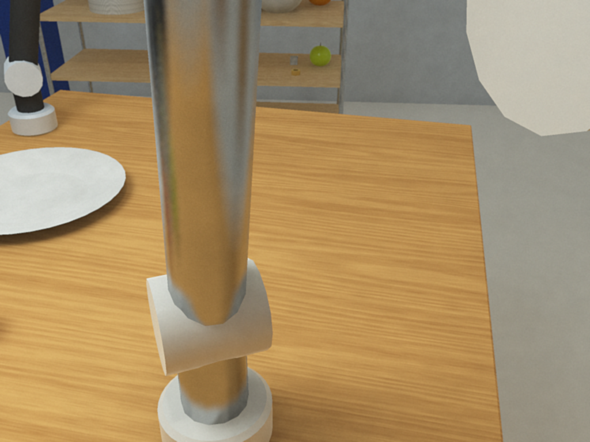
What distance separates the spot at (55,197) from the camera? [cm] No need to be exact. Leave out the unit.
76
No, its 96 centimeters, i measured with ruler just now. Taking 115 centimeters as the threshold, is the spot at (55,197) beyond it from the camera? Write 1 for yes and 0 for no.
0
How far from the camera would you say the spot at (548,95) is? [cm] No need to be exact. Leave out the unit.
18
